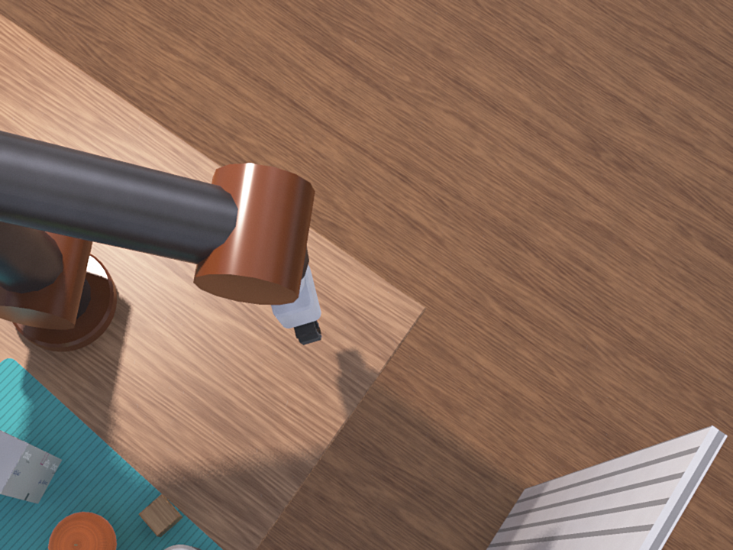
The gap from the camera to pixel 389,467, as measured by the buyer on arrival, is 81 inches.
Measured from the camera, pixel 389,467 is 81 inches away.
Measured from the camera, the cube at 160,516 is 50 inches away.
